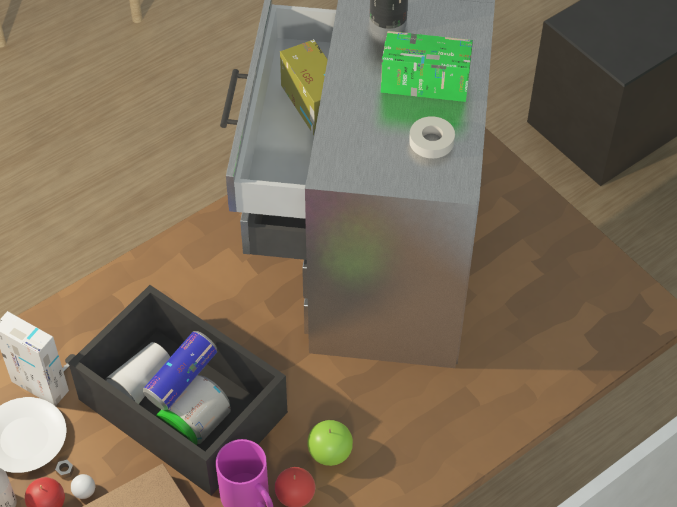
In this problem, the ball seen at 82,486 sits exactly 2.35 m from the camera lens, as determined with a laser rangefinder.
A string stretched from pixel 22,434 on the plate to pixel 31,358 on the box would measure 0.16 m.
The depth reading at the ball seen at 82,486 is 2.35 m.
